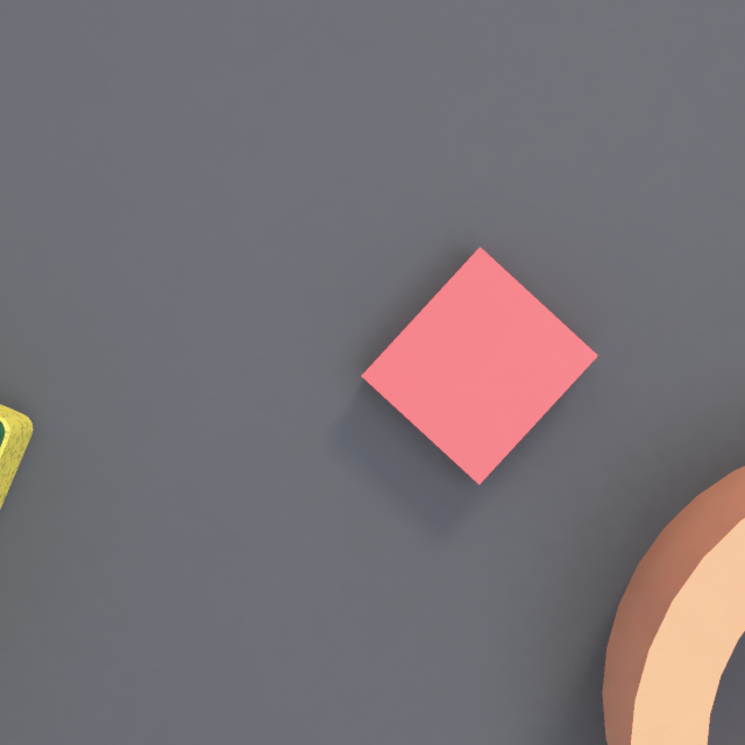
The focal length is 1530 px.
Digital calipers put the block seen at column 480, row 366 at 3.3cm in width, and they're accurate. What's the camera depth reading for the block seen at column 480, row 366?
28.9cm
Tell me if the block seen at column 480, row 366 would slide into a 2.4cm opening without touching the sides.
No
